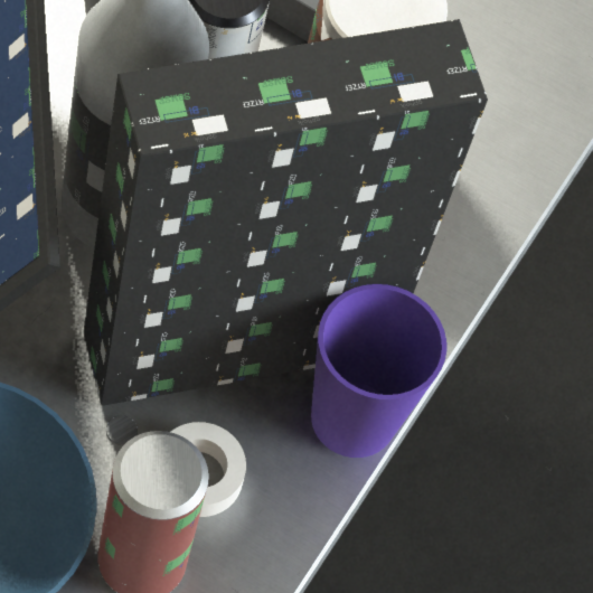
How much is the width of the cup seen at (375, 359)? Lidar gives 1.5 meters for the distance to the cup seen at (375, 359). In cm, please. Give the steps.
Depth ≈ 150.0 cm (from the question)
Endpoints: (318, 332), (416, 404)
Size in pixels = √((416 − 318)² + (404 − 332)²) = 122 px
Focal length ≈ 2460 px
Actual size = depth × size in pixels / focal length = 150.0 × 122 / 2460 = 7.4 cm
